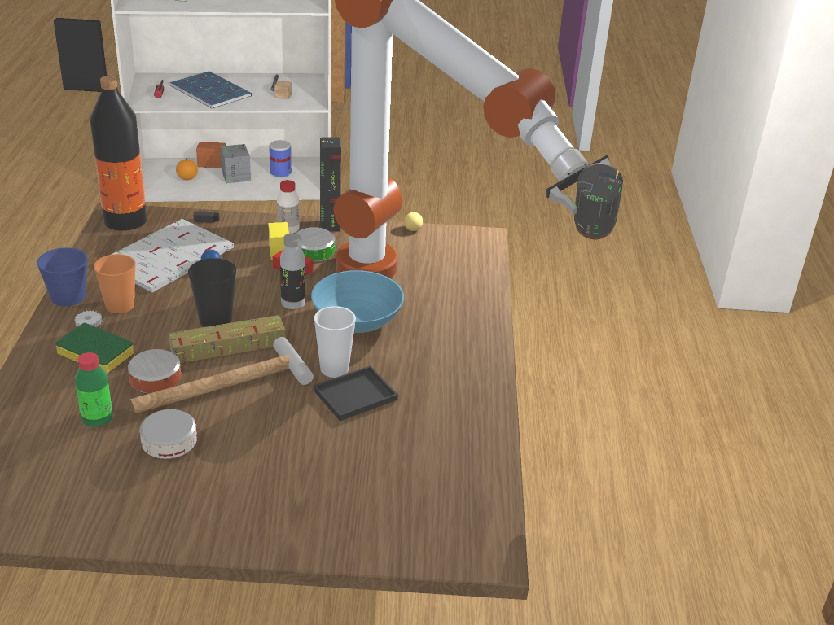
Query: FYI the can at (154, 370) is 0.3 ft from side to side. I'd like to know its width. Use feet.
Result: 0.3 ft
